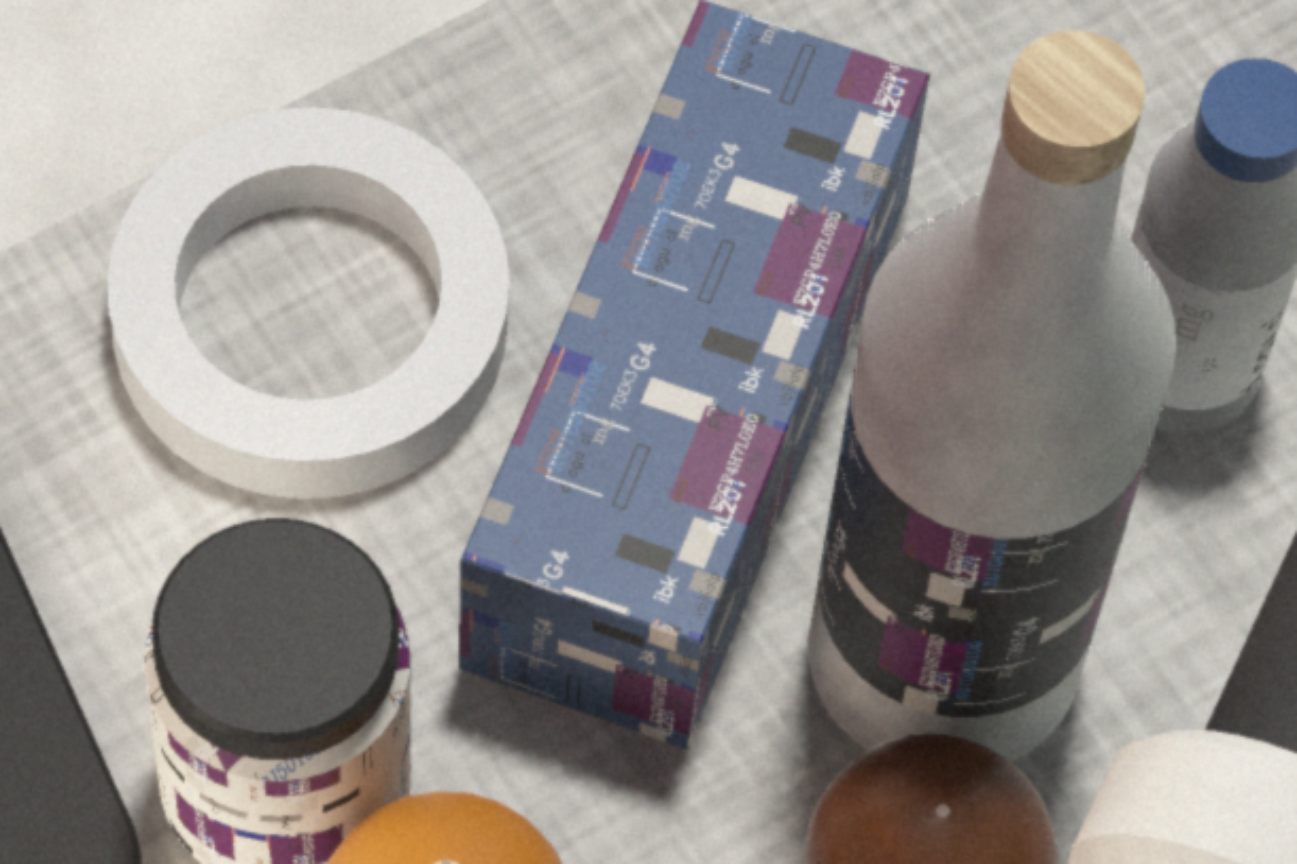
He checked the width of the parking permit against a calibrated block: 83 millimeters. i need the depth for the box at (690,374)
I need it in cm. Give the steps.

Real span ~ 7.9 cm
Opposite edges: (563, 318), (818, 420)
Apparent span = sqrt((818 - 563)**2 + (420 - 318)**2) = 275 px
Focal length ~ 4840 px
Distance from the camera = focal length * real span / apparent span = 4840 * 7.9 / 275 = 139.0 cm
